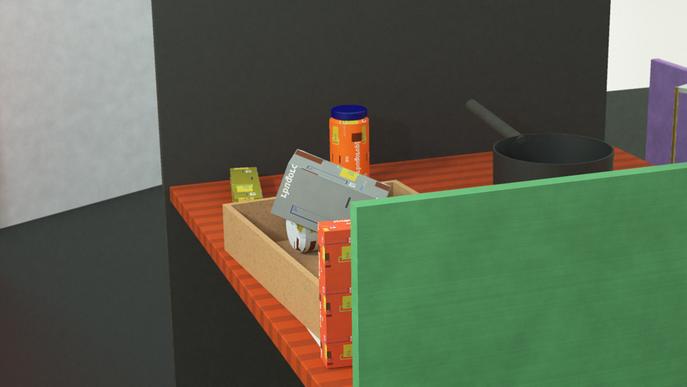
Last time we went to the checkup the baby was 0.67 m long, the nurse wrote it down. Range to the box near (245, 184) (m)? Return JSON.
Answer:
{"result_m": 2.24}
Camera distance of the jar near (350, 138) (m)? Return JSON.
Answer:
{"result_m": 2.27}
